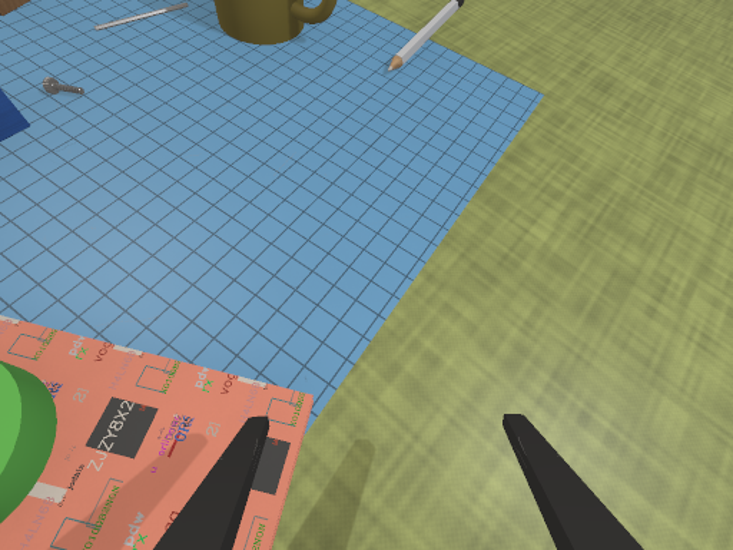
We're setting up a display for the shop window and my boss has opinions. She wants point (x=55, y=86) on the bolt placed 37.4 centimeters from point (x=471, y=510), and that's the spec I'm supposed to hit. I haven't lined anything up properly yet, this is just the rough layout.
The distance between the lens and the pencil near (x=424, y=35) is 30.1 centimeters.
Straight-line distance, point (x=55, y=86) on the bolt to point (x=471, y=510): 32.9 centimeters.
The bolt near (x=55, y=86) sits 23.2 centimeters from the camera.
